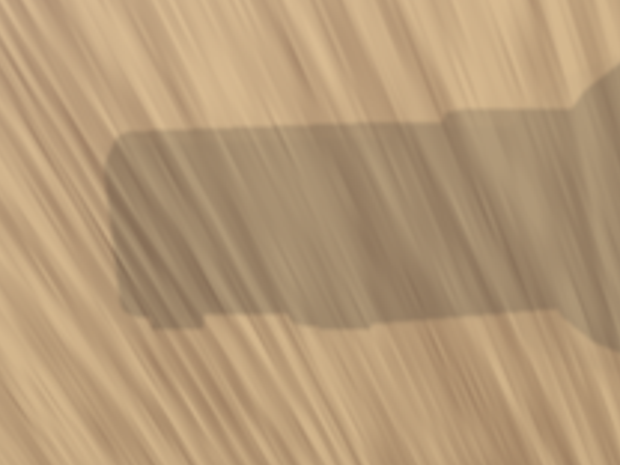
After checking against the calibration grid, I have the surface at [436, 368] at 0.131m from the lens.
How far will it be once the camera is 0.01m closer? 0.121m
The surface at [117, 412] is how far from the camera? 0.135m
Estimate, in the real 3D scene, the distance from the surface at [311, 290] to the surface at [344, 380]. 0.011m
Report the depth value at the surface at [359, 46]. 0.11m
